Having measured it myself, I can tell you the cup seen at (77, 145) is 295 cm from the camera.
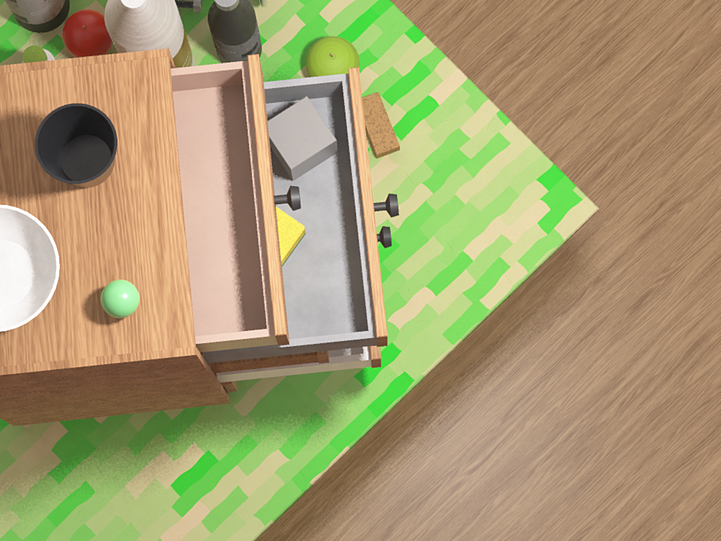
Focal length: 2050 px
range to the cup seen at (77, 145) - 295 cm.
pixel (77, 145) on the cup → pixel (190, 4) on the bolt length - 76 cm.
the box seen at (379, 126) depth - 359 cm.
